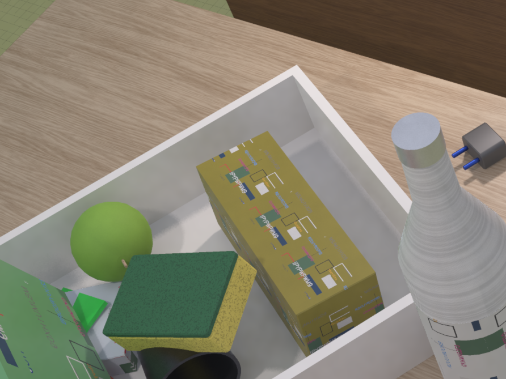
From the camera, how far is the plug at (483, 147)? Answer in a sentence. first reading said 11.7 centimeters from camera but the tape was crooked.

The range from the camera to the plug at (483, 147) is 110.2 centimeters.

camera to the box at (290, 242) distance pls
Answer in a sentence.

Measured from the camera, the box at (290, 242) is 100.5 centimeters away.

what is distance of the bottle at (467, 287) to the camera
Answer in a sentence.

In camera coordinates, the bottle at (467, 287) has a depth of 80.4 centimeters.

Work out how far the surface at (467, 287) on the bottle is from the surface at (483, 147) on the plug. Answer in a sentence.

The 3D distance between the surface at (467, 287) on the bottle and the surface at (483, 147) on the plug comes to 31.9 centimeters.

